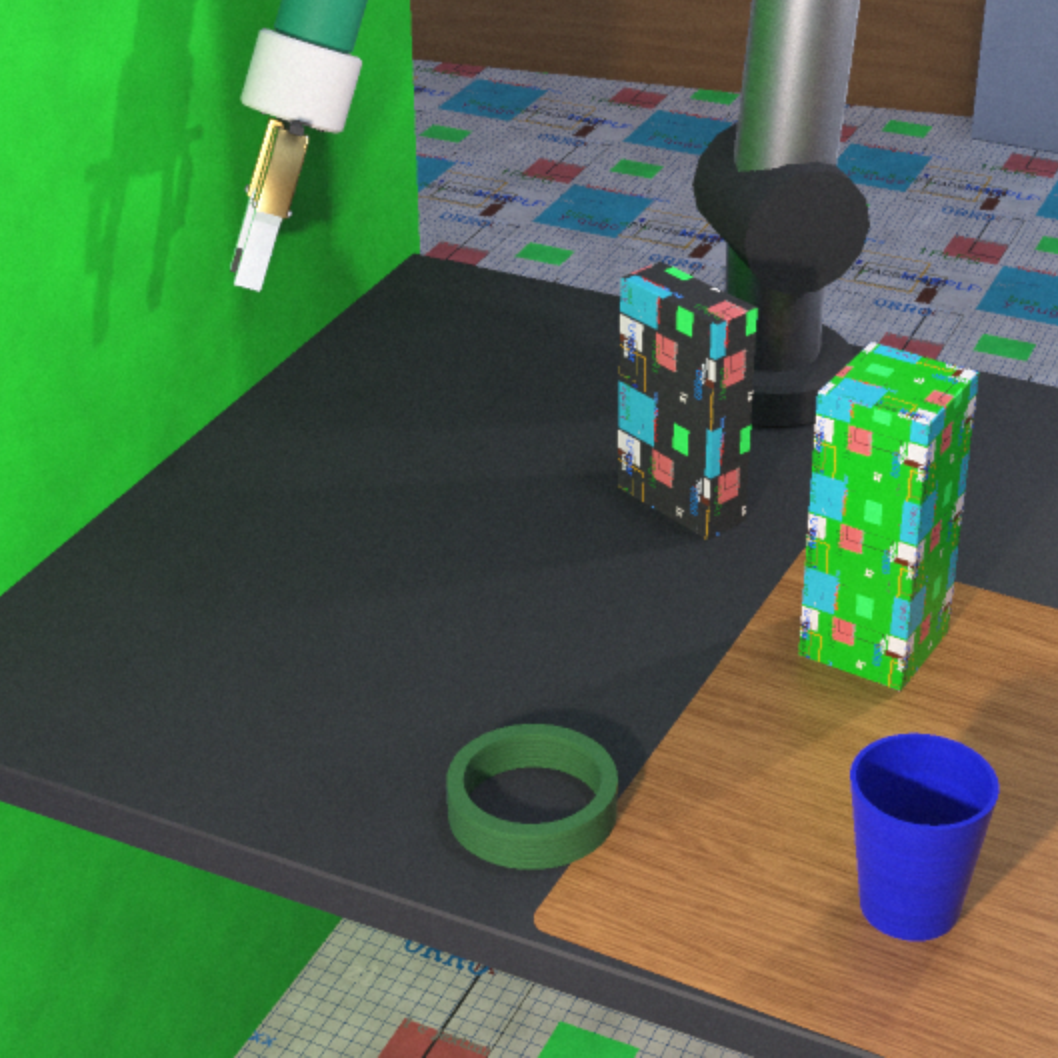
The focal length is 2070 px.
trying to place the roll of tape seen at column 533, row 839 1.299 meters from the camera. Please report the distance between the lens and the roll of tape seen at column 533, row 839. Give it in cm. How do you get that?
Real size ≈ 9.1 cm
Edge pixels: (449, 797), (617, 797)
Size in pixels = 617 − 449 = 168 px
Distance from the camera = focal length × real size ÷ size in pixels = 2070 × 9.1 ÷ 168 = 112.1 cm
